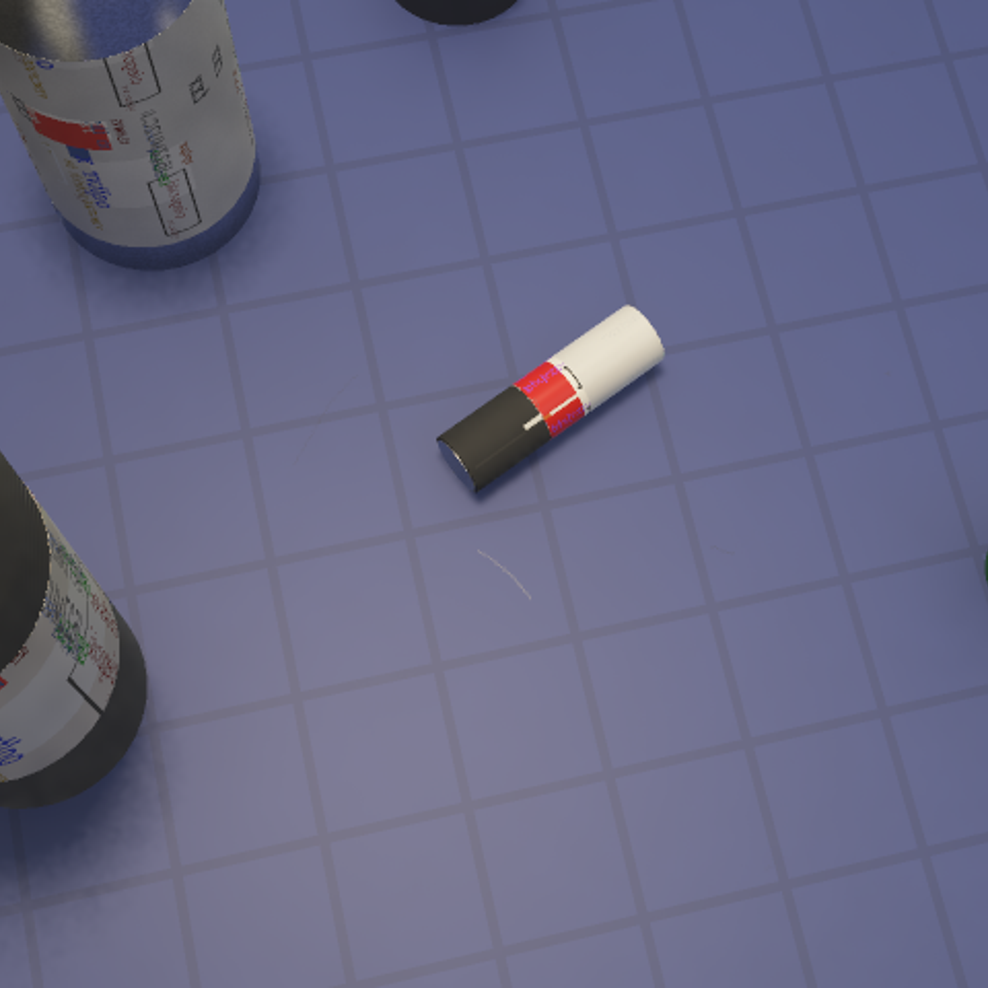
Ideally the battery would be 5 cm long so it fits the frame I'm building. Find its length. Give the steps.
Depth ≈ 48.4 cm
Edges: (451, 468), (652, 325)
Apparent size = √((652 − 451)² + (468 − 325)²) = 247 px
Focal length ≈ 1800 px
Real size = depth × apparent size ÷ focal length = 48.4 × 247 ÷ 1800 = 6.6 cm
